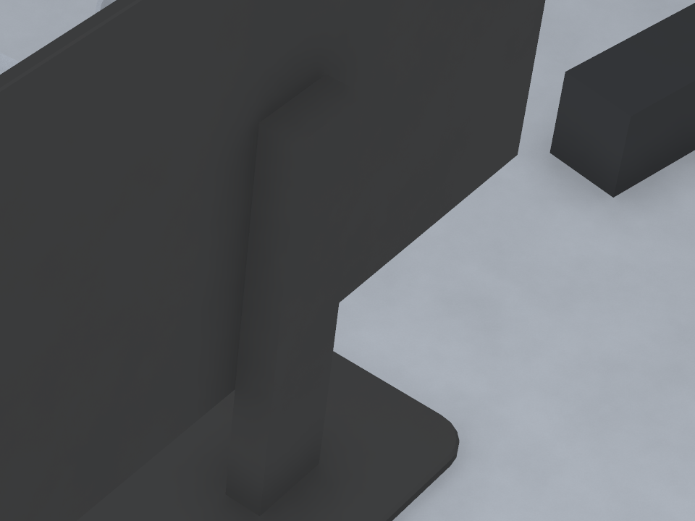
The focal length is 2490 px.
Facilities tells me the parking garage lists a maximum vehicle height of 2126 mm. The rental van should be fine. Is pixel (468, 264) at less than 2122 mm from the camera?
yep
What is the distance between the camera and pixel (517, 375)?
1524 mm
